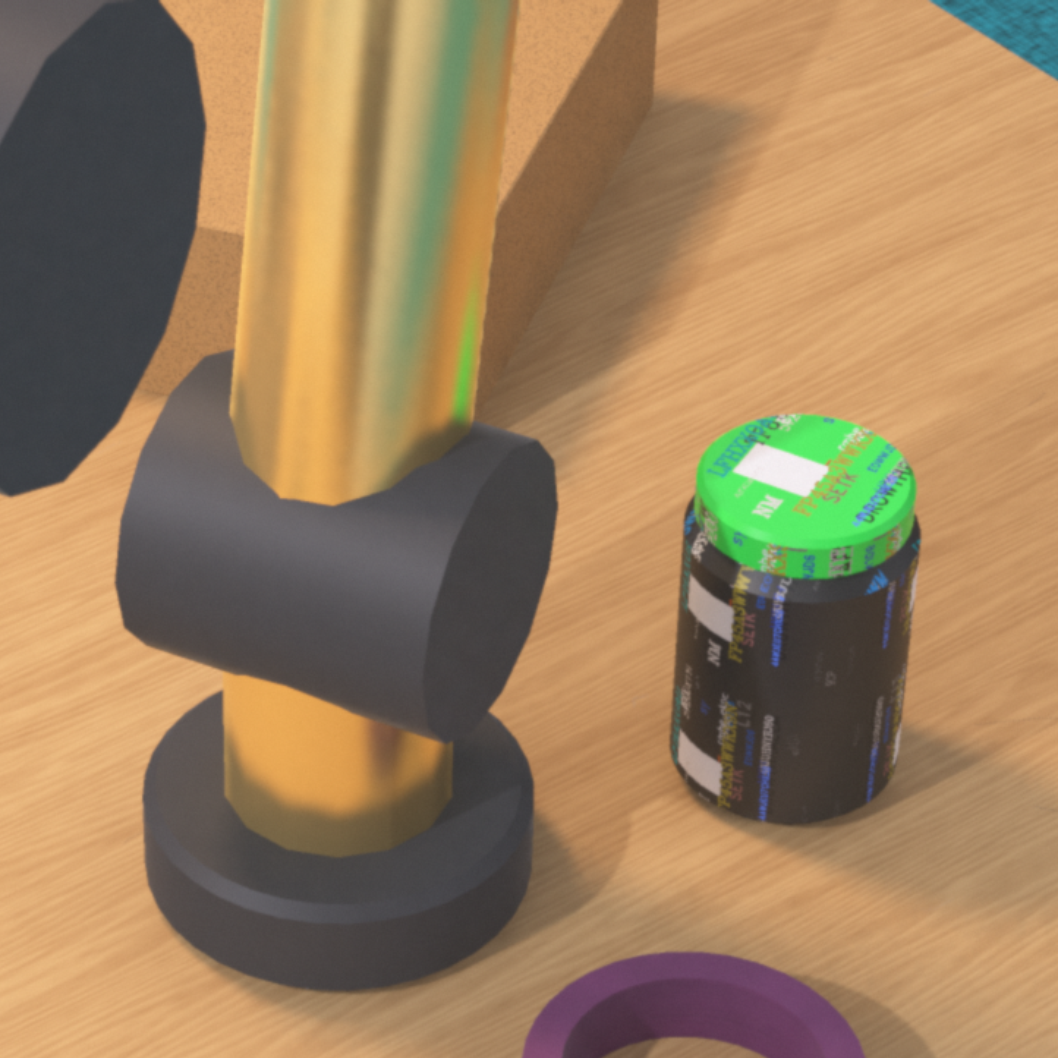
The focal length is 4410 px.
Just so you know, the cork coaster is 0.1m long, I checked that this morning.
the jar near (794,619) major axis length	0.13m.
